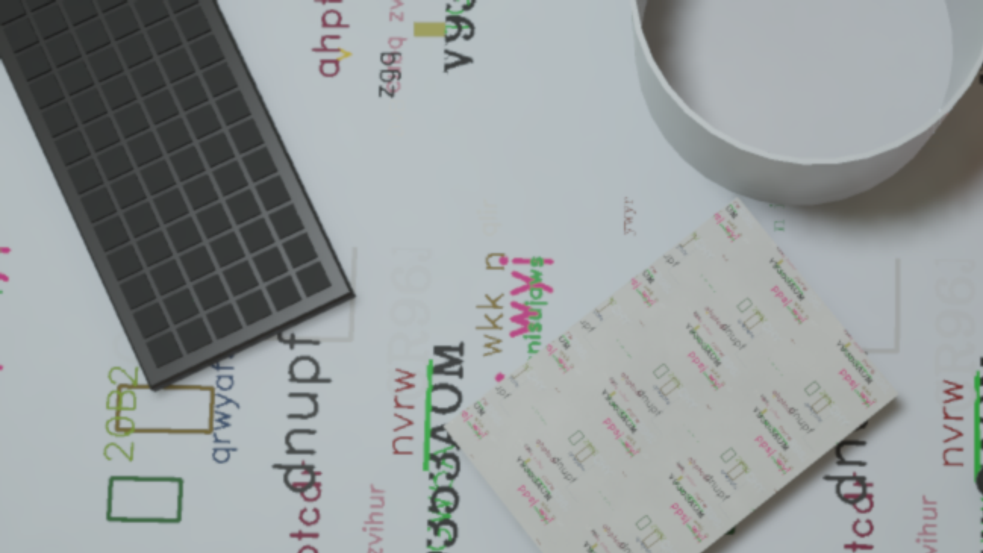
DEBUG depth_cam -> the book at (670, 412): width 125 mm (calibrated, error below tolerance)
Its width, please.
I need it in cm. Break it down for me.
Real span = 12.5 cm (given)
No estimate is needed, so the answer is 12.5 cm.
